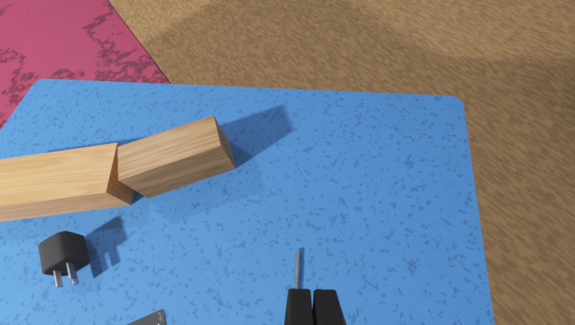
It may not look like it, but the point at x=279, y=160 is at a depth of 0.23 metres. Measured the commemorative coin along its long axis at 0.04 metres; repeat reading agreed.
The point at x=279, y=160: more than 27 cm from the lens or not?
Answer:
no
